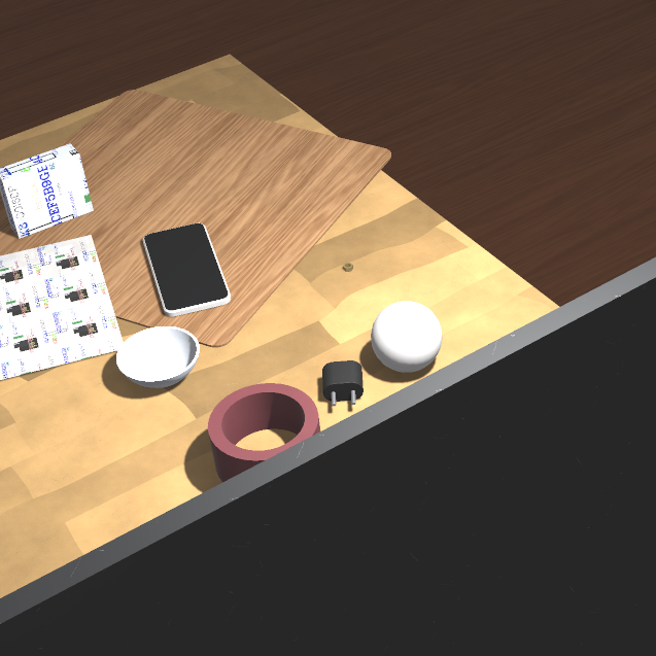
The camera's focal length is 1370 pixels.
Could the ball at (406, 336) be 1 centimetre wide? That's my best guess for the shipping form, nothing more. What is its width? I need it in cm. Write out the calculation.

Depth: about 132.0 cm
Edge pixels: (371, 336), (441, 336)
Size in the image = 441 - 371 = 70 px
Physical size = depth * size in the image / focal length = 132.0 * 70 / 1370 = 6.7 cm
